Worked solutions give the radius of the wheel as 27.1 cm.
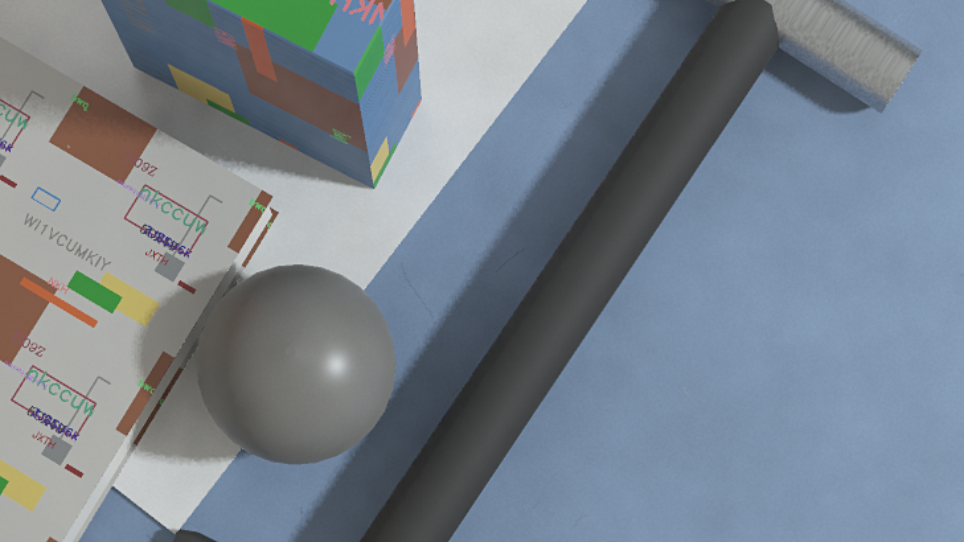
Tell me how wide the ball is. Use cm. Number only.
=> 6.6
